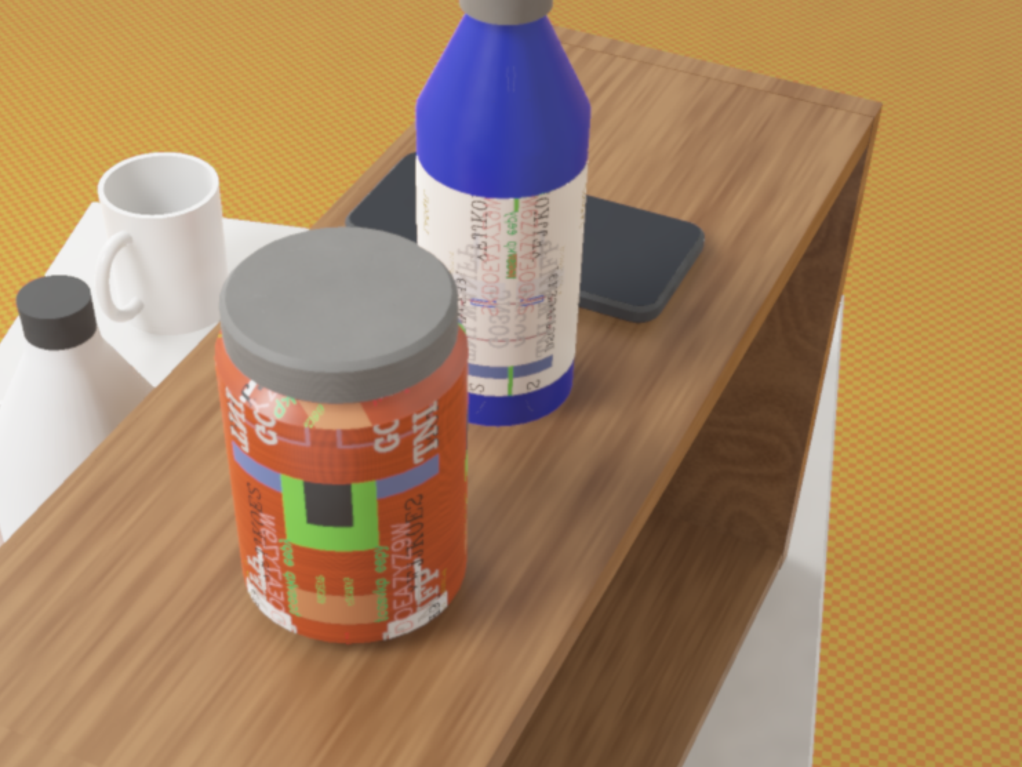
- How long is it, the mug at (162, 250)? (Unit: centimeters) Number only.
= 12.5
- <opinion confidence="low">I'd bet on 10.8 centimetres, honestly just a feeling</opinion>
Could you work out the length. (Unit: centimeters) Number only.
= 12.5
